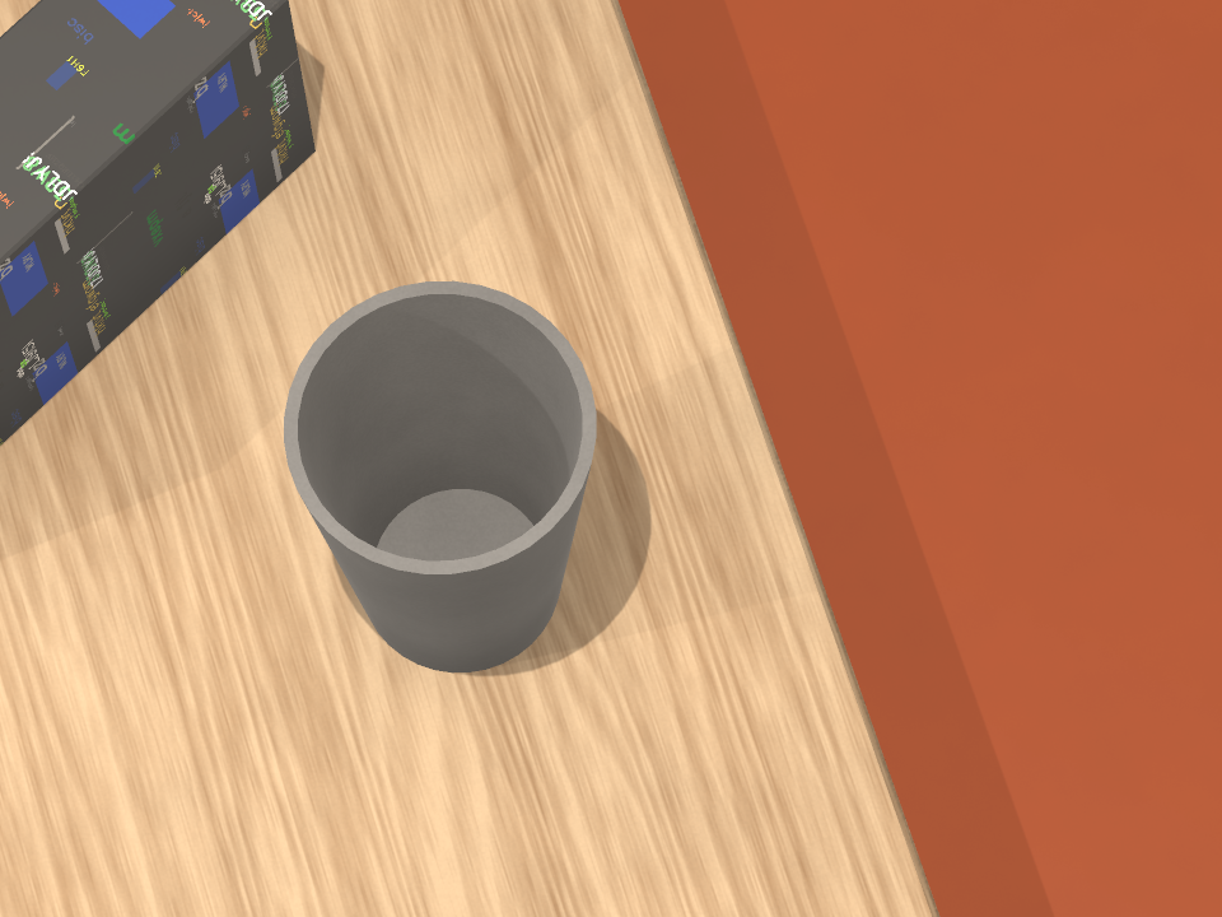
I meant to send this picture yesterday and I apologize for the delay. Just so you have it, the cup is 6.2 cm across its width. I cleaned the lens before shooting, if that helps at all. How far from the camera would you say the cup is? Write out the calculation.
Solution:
Actual size ≈ 6.2 cm (given)
Edges: (327, 542), (592, 392)
Size in pixels = √((592 − 327)² + (542 − 392)²) = 305 px
Focal length ≈ 4780 px
Depth = focal length × actual size ÷ size in pixels = 4780 × 6.2 ÷ 305 = 97.2 cm
